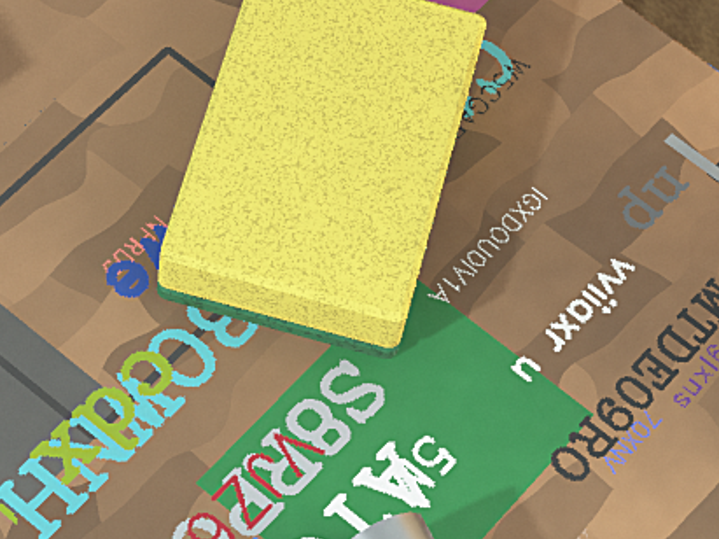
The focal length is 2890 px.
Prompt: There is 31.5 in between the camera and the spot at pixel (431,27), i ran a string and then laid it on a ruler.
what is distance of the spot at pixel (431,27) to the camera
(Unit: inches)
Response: 31.5

